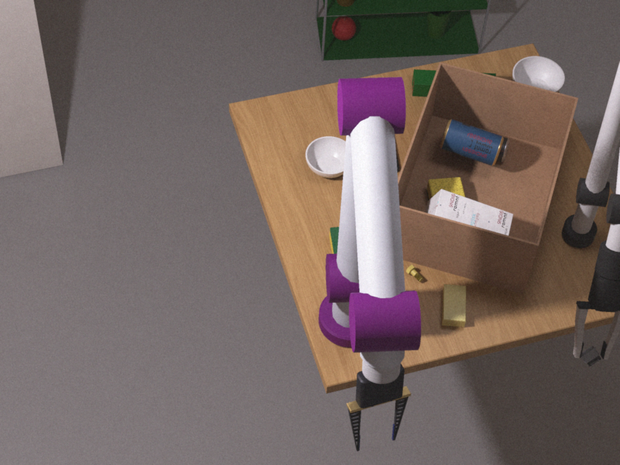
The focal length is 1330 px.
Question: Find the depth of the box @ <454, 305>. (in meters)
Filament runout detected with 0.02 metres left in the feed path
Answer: approx. 2.65 metres

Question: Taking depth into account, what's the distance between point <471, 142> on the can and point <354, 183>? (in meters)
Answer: approx. 0.73 metres

